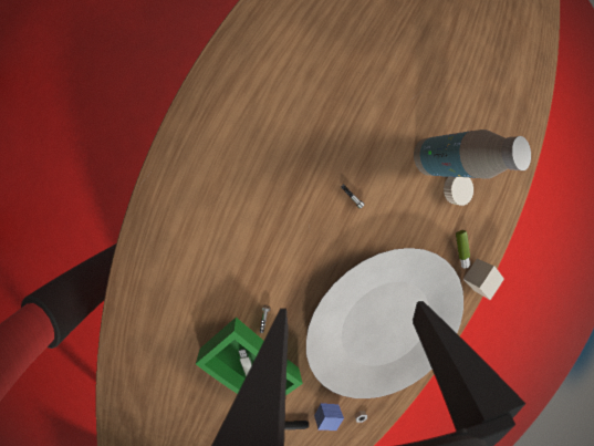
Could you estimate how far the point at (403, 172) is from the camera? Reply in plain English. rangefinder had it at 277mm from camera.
The camera is 277mm from the point at (403, 172).
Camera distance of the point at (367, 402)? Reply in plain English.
That's 329mm.
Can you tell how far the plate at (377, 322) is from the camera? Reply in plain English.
That's 300mm.
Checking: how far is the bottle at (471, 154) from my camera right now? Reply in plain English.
The depth is 185mm.
